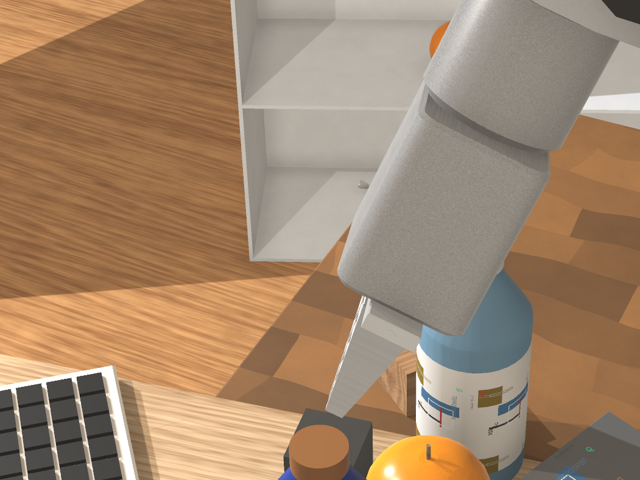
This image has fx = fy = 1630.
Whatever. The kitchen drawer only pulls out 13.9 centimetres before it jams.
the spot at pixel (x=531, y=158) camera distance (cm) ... 52.3
